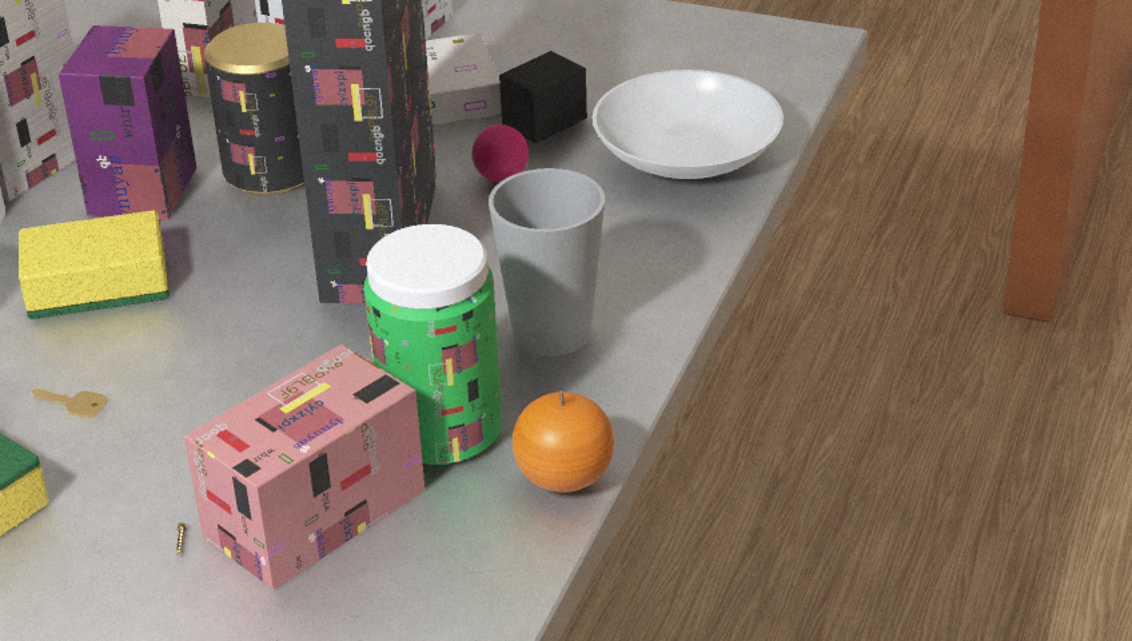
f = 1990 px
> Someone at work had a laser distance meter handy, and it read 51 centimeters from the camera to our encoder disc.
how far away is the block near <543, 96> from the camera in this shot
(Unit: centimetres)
153
